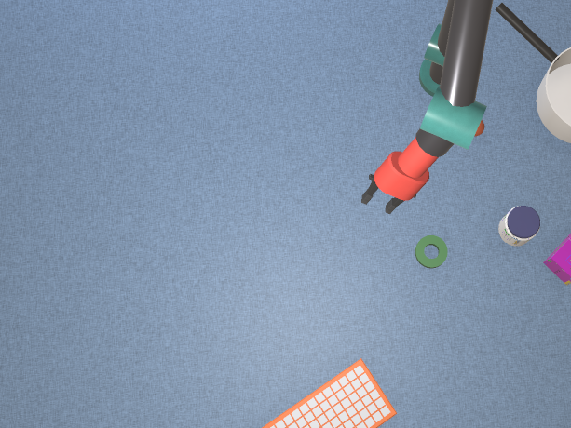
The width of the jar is 0.07 m.
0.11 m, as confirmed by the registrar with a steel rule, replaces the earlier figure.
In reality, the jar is 0.11 m wide.
